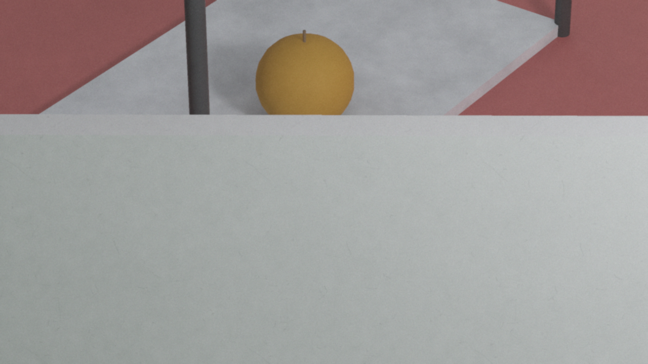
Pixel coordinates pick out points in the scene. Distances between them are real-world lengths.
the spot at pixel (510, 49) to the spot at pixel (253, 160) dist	79.3 centimetres
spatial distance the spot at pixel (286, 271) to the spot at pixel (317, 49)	60.1 centimetres
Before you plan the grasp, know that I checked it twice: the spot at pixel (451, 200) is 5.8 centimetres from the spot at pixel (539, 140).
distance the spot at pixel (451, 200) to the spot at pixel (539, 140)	5.8 centimetres
